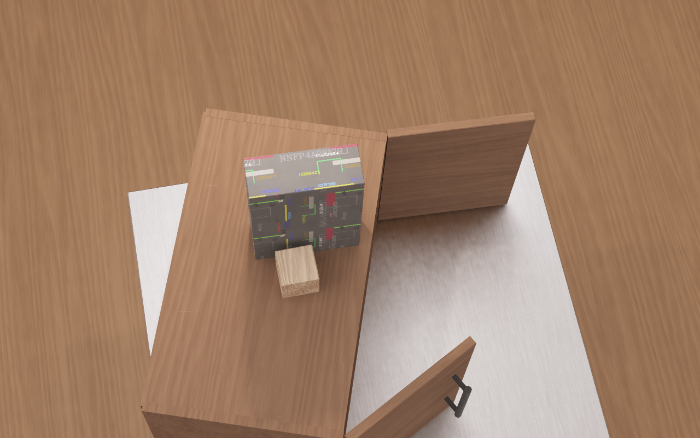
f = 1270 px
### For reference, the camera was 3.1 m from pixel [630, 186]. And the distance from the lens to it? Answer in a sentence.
That's given as 3.1 m.

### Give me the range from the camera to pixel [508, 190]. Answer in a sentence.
The camera is 2.16 m from pixel [508, 190].

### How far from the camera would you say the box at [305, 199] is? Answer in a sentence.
It's 1.66 m away.

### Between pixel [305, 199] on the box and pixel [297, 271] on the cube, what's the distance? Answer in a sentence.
It comes to 0.14 m.

